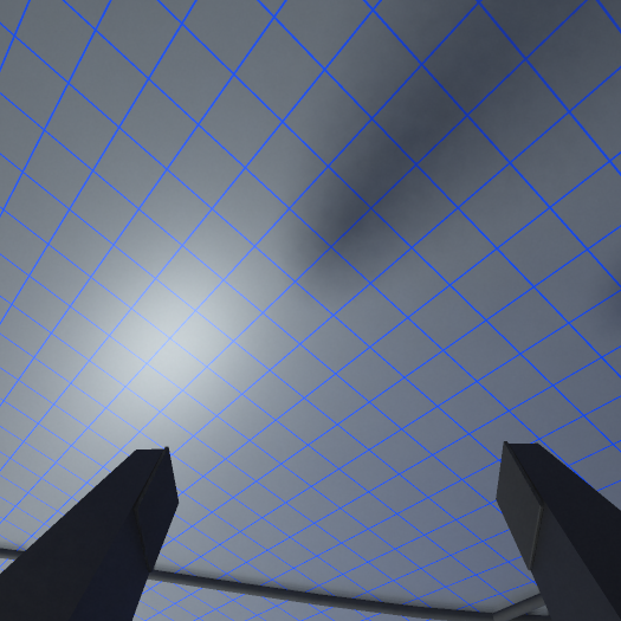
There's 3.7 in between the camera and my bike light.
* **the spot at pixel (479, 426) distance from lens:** 5.4 in
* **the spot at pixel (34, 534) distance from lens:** 8.1 in
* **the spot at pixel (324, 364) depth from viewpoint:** 5.3 in
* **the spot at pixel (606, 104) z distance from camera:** 3.6 in
